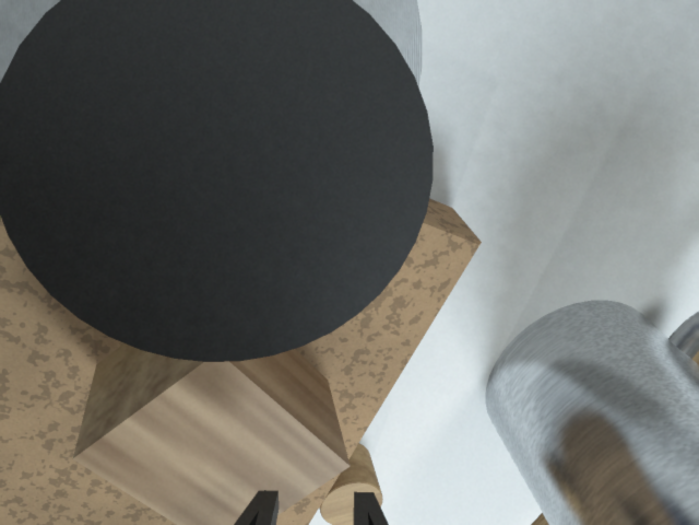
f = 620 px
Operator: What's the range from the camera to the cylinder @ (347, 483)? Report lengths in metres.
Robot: 0.221 metres
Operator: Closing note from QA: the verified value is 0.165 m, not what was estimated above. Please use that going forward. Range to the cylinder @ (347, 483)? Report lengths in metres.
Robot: 0.165 metres
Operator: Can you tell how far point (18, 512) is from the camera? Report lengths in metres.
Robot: 0.142 metres
